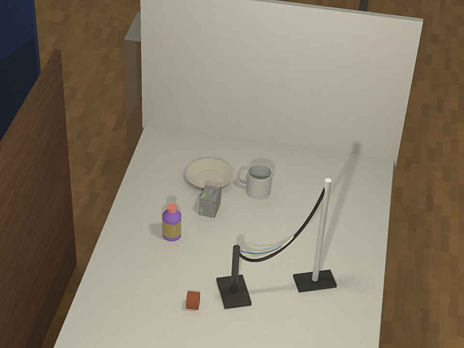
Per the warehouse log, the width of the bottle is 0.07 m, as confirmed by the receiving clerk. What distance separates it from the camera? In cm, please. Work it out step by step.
Actual size: about 7.0 cm (given)
Opposite edges: (162, 222), (181, 222)
Size in the image = 181 - 162 = 19 px
Focal length: about 1010 px
Distance from the camera = focal length * actual size / size in the image = 1010 * 7.0 / 19 = 372.1 cm
